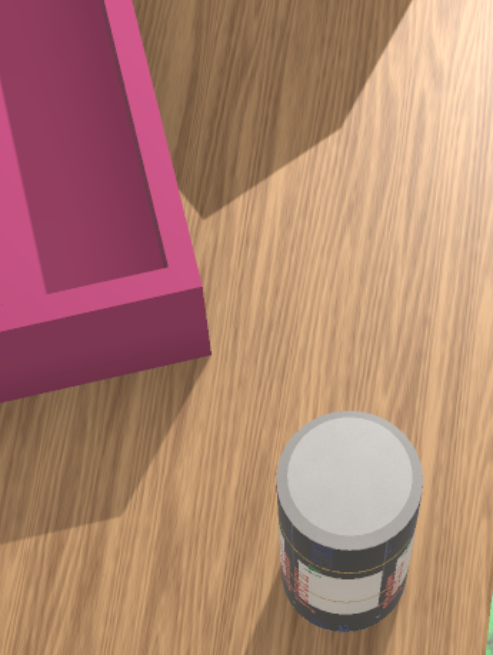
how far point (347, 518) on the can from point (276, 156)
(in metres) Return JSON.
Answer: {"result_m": 0.256}
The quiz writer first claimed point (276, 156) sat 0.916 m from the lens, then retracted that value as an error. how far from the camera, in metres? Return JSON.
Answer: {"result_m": 0.878}
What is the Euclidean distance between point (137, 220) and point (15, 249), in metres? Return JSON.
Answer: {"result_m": 0.057}
